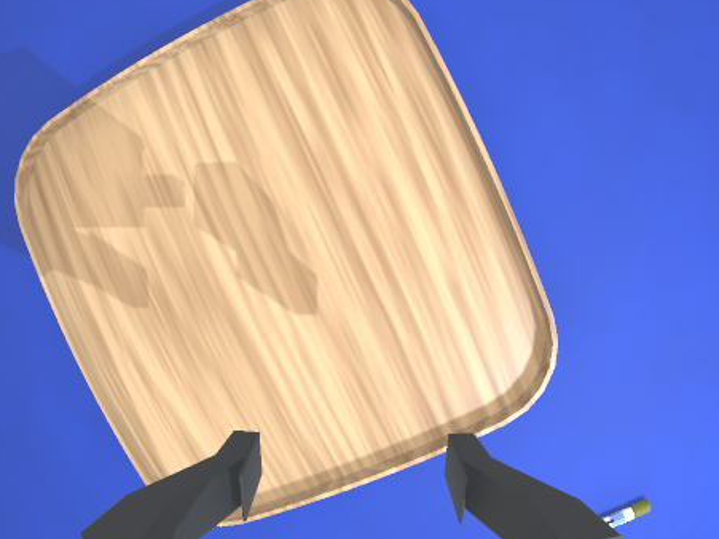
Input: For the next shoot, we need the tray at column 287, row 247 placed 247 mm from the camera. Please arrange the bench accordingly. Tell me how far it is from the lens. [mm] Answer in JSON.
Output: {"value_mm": 233}
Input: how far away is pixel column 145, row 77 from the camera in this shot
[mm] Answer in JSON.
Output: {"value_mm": 223}
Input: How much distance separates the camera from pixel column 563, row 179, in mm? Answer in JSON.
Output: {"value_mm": 230}
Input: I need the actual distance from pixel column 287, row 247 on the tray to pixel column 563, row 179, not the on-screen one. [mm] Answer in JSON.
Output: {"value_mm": 143}
